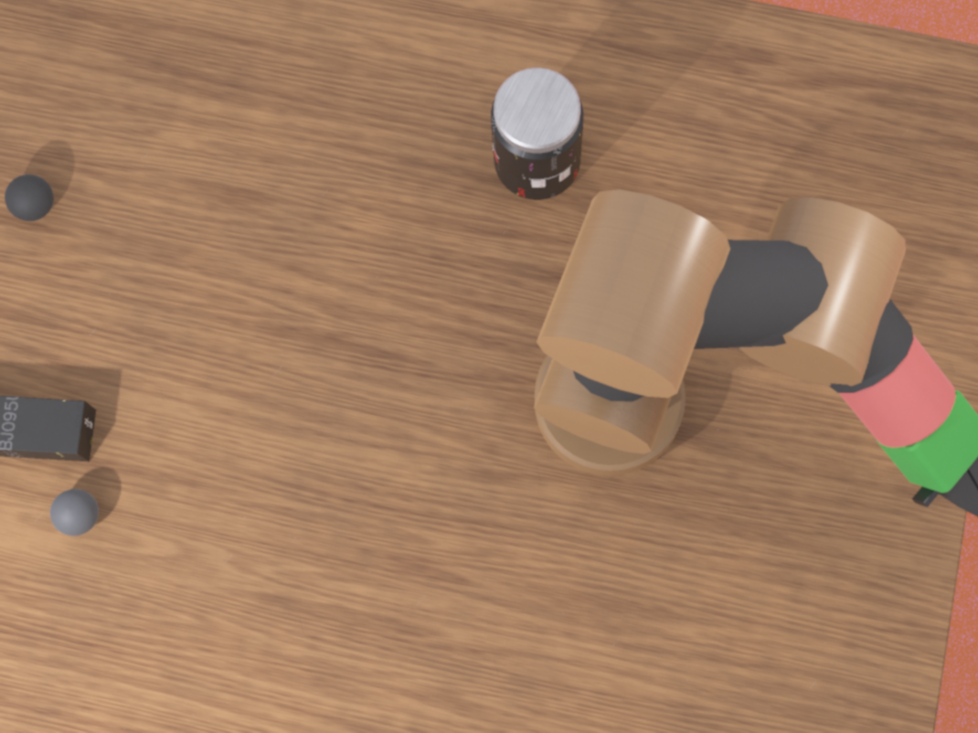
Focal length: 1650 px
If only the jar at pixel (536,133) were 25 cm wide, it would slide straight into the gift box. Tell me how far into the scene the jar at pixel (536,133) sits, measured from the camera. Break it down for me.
Actual size: about 7.7 cm
Opposite edges: (492, 133), (581, 133)
Size in pixels = 581 - 492 = 89 px
Distance from the camera = focal length * actual size / size in pixels = 1650 * 7.7 / 89 = 142.8 cm
